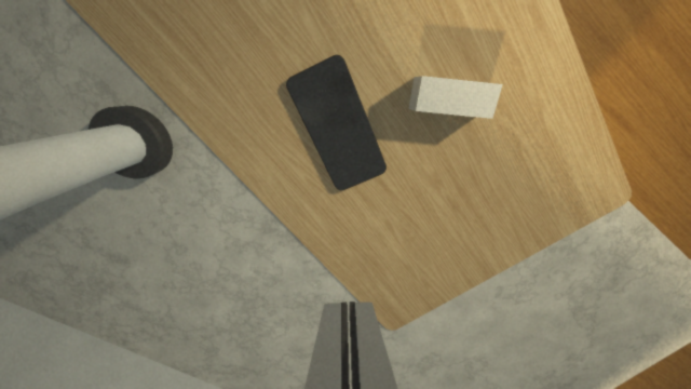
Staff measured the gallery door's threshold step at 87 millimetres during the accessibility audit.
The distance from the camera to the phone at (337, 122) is 334 millimetres.
